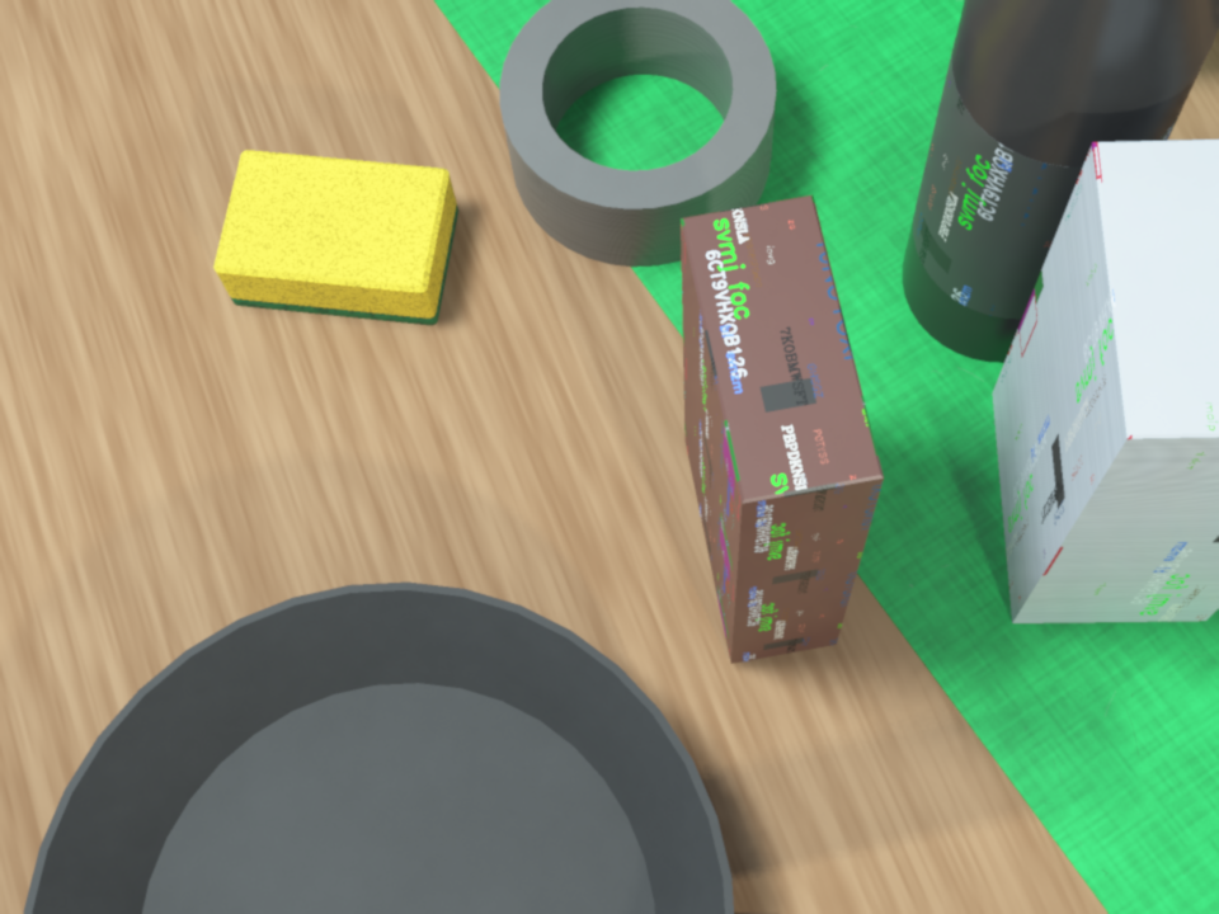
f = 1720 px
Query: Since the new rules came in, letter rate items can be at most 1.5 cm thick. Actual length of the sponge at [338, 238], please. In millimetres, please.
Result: around 91 mm
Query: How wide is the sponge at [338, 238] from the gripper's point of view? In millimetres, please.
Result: around 62 mm
